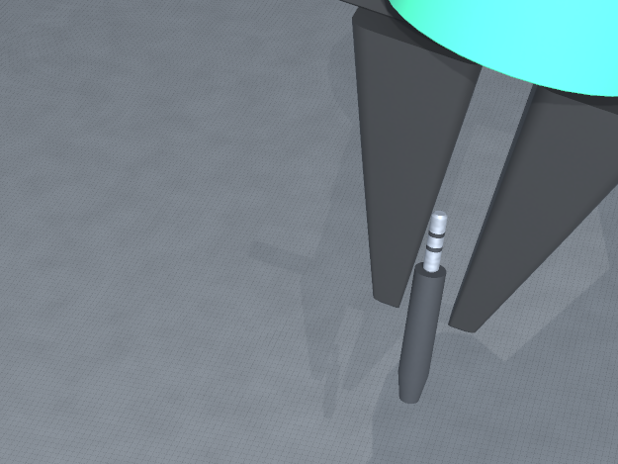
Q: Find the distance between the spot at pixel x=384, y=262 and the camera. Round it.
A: 33 cm
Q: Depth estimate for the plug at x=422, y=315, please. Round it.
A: 34 cm
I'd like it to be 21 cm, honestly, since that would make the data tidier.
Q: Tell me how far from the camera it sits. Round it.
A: 34 cm
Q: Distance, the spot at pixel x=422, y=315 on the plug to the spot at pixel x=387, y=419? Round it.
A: 178 cm
